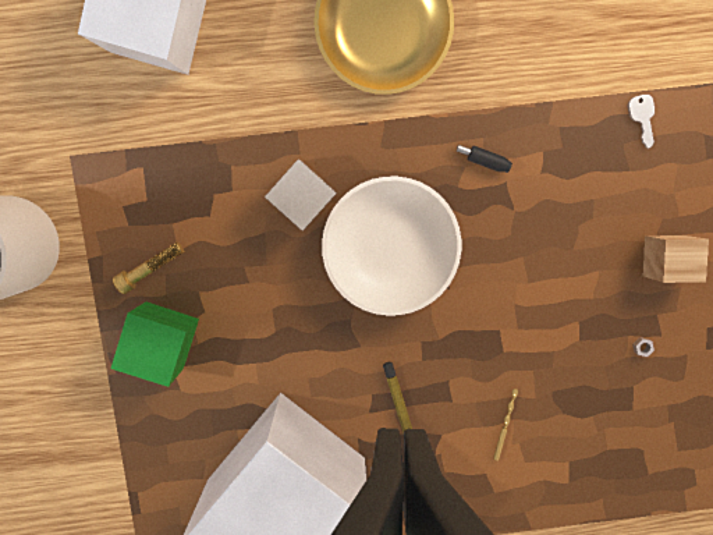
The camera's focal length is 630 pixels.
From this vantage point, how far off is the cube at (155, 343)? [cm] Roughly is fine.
Looks like 44 cm.
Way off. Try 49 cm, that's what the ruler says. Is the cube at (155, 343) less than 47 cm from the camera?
no
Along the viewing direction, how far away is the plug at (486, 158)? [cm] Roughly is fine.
51 cm.
